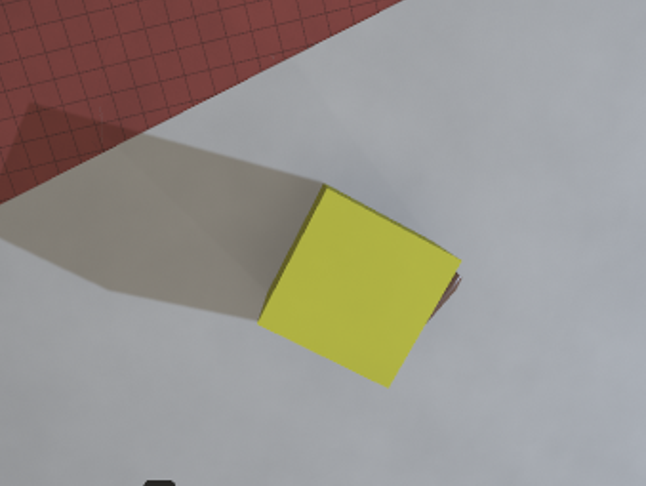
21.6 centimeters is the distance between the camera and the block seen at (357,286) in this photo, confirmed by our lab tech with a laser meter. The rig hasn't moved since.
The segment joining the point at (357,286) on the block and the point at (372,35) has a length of 11 centimeters.
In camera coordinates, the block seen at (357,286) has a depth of 21.6 centimeters.
